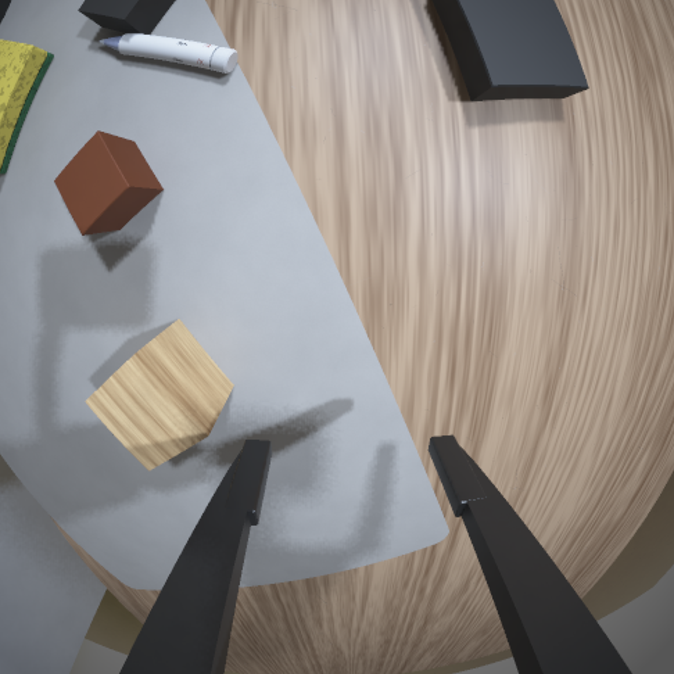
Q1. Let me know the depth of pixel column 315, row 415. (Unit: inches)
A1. 7.6 inches

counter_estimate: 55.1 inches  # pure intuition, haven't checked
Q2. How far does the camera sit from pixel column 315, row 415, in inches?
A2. 7.6 inches

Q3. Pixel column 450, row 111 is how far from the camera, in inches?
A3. 5.4 inches

